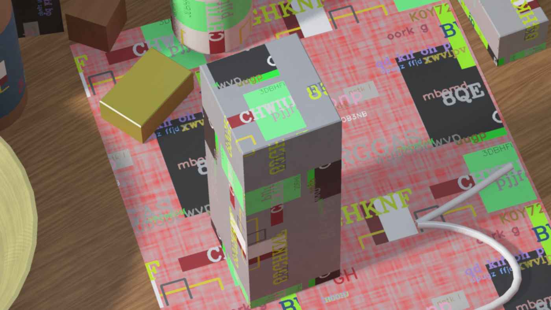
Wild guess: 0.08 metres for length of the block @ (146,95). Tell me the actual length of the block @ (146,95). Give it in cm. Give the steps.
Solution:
Distance from the camera: about 170.5 cm
Endpoints: (116, 127), (177, 62)
Size in pixels = sqrt((177 - 116)^2 + (127 - 62)^2) = 89 px
Focal length: about 2380 px
Physical size = distance from the camera * size in pixels / focal length = 170.5 * 89 / 2380 = 6.4 cm
